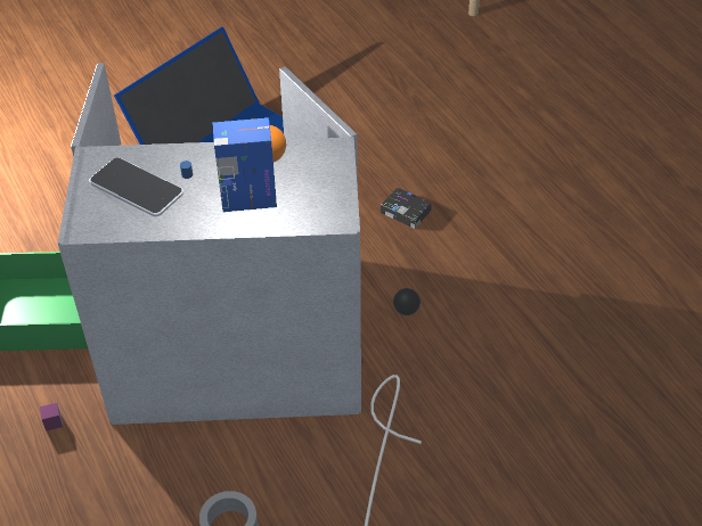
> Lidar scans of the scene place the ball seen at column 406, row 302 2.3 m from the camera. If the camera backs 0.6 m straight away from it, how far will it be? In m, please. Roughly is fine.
2.9 m
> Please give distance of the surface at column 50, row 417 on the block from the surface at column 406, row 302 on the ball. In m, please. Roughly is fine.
0.7 m
